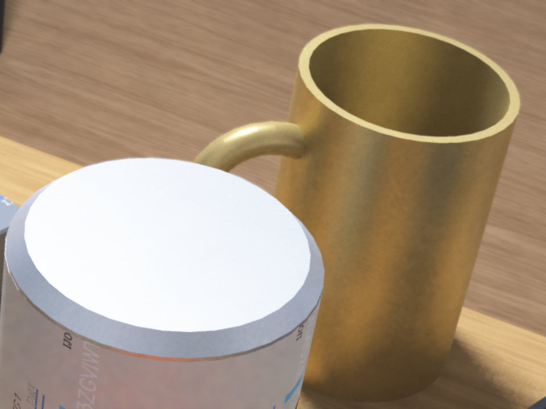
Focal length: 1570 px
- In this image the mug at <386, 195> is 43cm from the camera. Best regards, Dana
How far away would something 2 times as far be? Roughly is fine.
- 86cm
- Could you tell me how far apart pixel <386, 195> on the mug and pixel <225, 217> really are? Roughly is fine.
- 8cm
